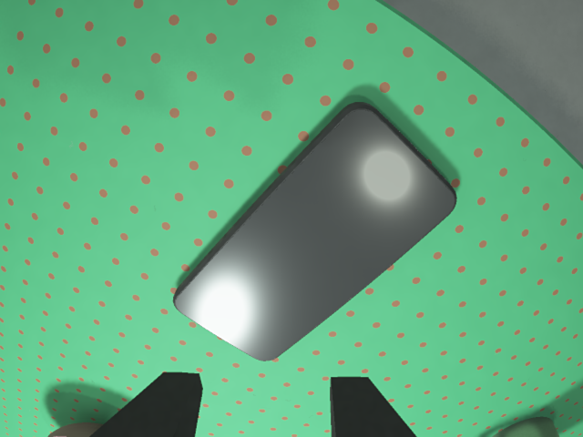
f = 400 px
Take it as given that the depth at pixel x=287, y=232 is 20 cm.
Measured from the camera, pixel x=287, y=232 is 20 cm away.
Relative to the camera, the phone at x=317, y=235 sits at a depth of 20 cm.
